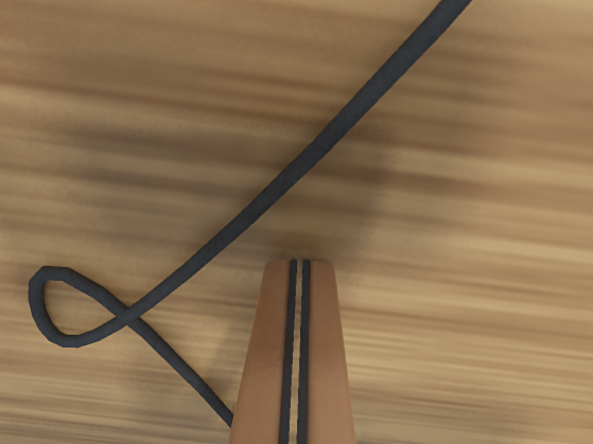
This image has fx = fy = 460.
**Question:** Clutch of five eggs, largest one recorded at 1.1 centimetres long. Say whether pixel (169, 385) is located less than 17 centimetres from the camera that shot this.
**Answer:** Yes

